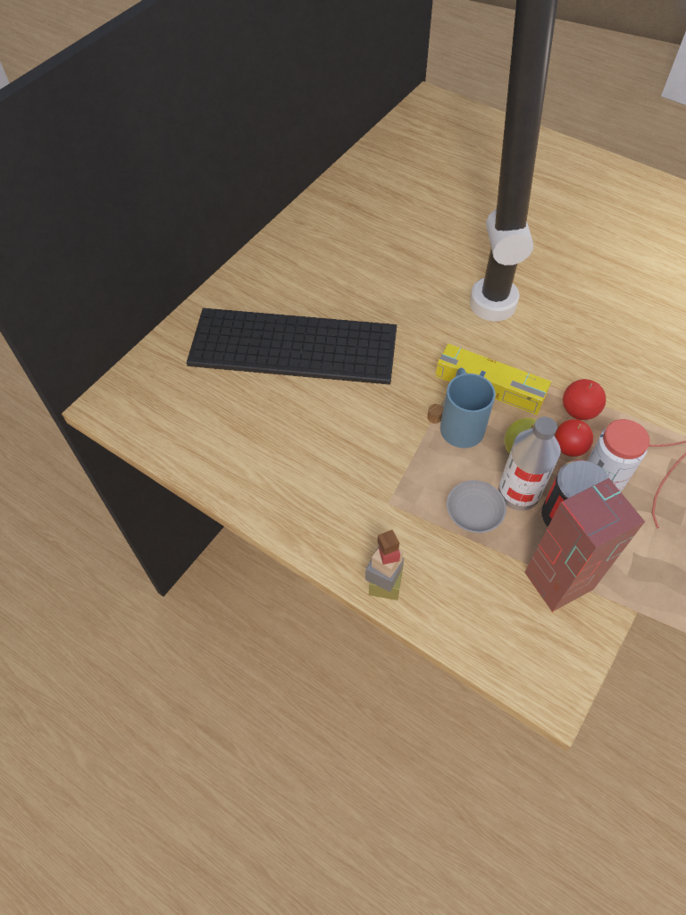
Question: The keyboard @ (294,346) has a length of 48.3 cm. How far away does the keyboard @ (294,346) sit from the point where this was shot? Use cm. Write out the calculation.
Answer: True span = 48.3 cm (as stated)
Edges: (194, 336), (393, 354)
Span in the image = √((393 - 194)² + (354 - 336)²) = 200 px
Focal length ≈ 730 px
Distance from the camera = focal length · true span / span in the image = 730 · 48.3 / 200 = 176.3 cm
